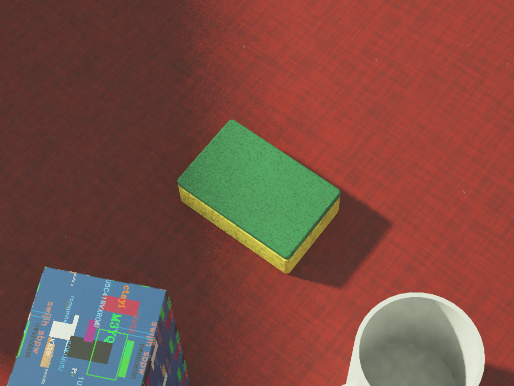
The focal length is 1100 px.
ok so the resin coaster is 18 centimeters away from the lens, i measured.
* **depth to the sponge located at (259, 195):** 76 centimeters
